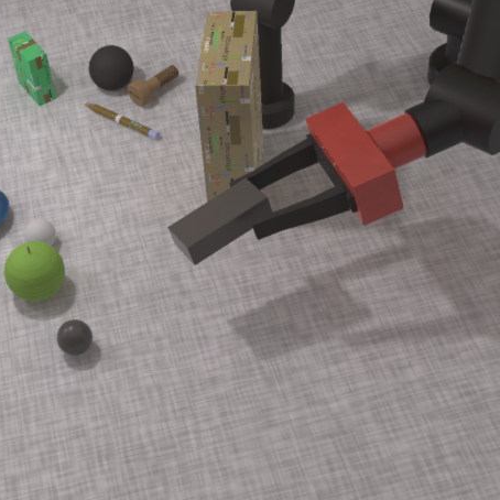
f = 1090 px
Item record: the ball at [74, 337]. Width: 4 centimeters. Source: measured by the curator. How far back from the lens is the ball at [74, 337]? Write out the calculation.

Actual span ≈ 4.0 cm (your figure)
Edge pixels: (56, 337), (91, 337)
Apparent span = 91 − 56 = 35 px
Distance from the camera = focal length × actual span / apparent span = 1090 × 4.0 / 35 = 124.6 cm
